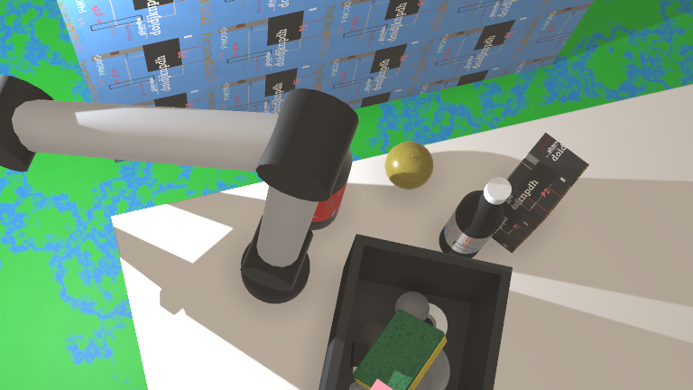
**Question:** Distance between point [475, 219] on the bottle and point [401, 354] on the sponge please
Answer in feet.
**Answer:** 0.7 ft

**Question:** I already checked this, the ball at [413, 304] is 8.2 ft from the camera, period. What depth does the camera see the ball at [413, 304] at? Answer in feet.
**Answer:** 8.2 ft

